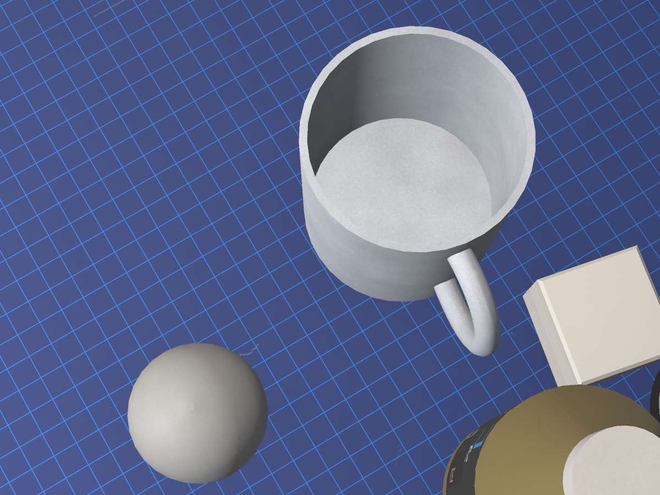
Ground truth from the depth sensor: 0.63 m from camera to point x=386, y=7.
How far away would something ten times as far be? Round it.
6.3 m
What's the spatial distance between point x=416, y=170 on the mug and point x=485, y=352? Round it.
0.12 m
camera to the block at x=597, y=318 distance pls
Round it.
0.55 m
